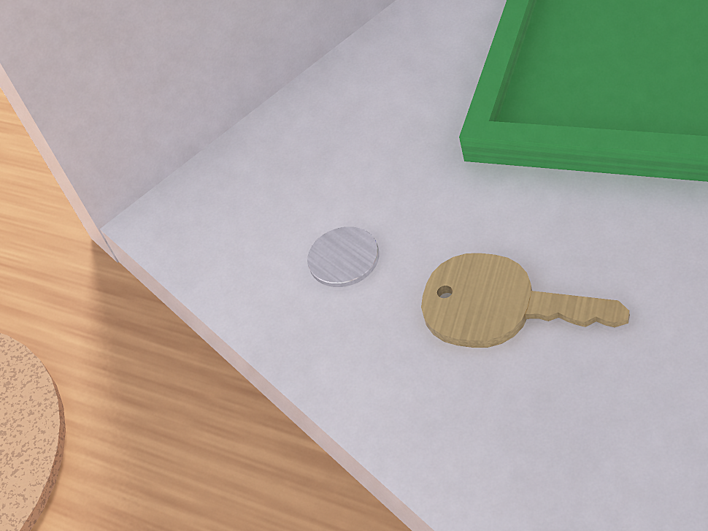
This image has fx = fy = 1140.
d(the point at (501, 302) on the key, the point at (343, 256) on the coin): 4.7 centimeters.
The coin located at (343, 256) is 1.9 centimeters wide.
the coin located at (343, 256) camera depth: 30.3 centimeters.
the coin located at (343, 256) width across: 1.9 centimeters.
